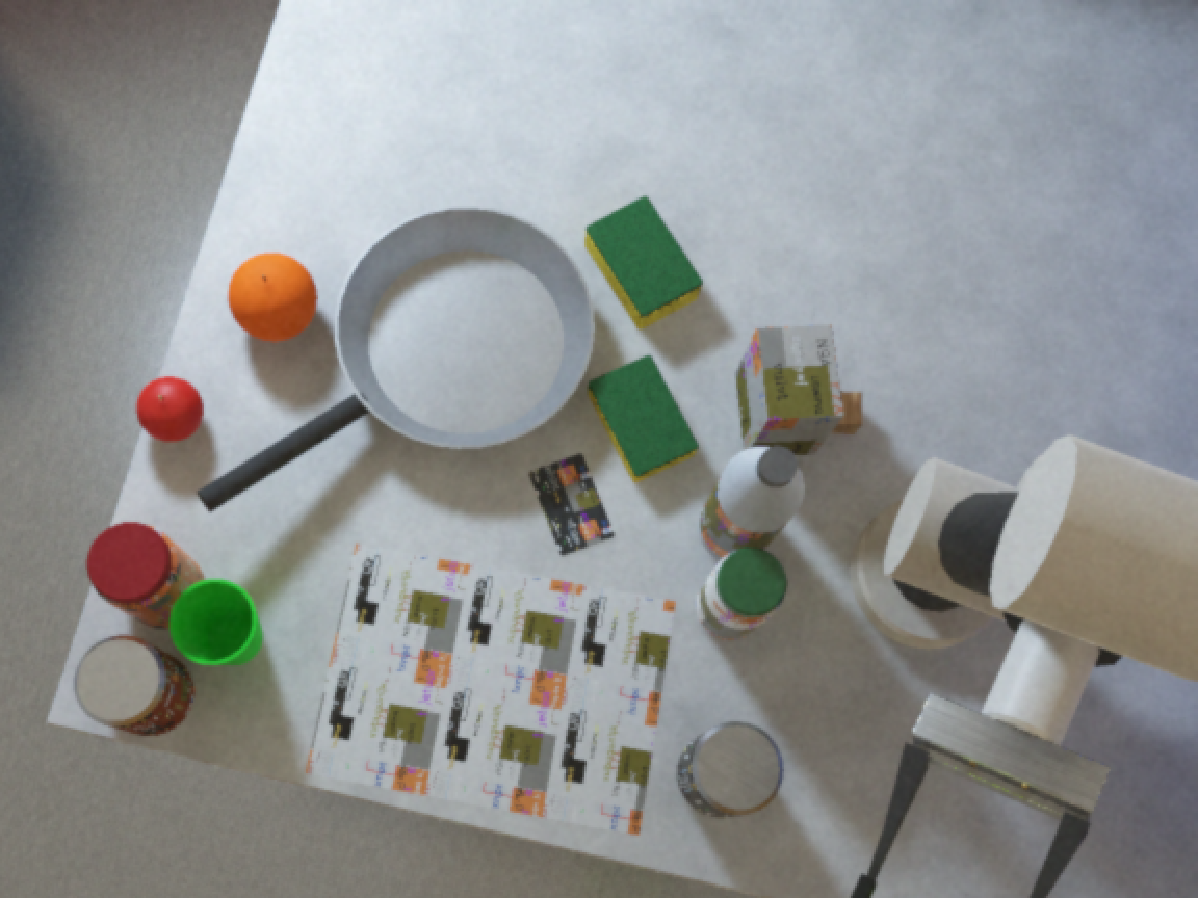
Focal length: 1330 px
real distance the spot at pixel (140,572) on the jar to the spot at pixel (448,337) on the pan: 371 mm
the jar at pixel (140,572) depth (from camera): 1080 mm
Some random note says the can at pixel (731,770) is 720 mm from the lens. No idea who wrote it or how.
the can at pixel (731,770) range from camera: 1067 mm
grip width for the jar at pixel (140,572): 80 mm
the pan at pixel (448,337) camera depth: 1270 mm
